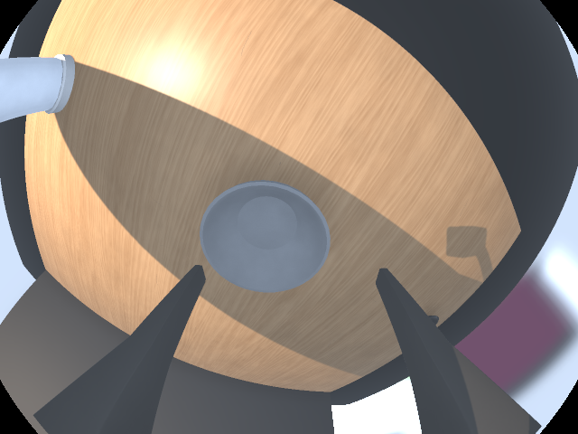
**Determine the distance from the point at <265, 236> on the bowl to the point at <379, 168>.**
14.2 cm or so.

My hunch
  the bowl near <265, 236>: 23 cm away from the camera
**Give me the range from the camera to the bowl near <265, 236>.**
About 22.4 cm from the camera.

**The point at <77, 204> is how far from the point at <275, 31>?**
I get 36.4 cm.

